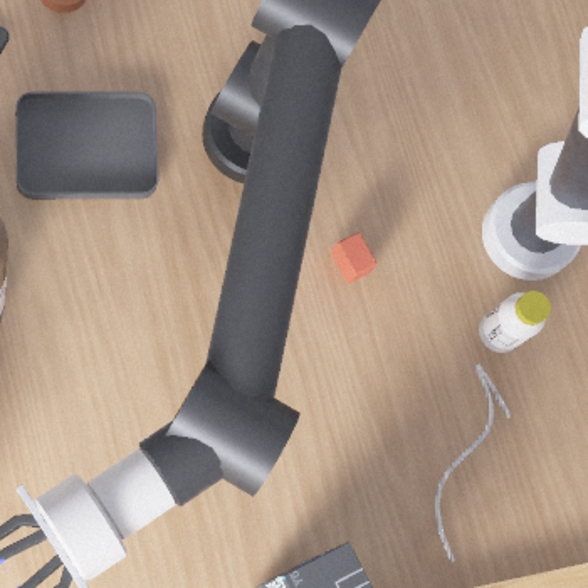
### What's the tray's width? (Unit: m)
Maybe 0.14 m.

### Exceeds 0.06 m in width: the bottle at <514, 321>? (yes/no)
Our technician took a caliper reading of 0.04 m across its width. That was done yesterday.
No.

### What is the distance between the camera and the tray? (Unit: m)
Depth: 1.59 m.

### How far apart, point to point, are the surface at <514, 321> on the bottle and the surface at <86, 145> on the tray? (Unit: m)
Straight line: 0.43 m.

